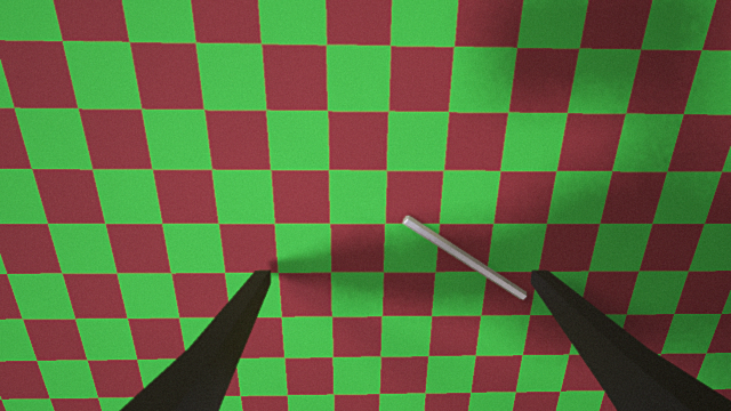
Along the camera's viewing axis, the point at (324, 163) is 11.6 centimeters out.
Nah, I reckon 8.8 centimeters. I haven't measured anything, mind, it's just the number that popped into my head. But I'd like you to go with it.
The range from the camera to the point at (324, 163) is 11.6 centimeters.
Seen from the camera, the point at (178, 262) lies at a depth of 12.6 centimeters.
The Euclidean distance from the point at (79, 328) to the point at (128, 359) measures 2 centimeters.
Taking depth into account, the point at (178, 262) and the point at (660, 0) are 16.3 centimeters apart.
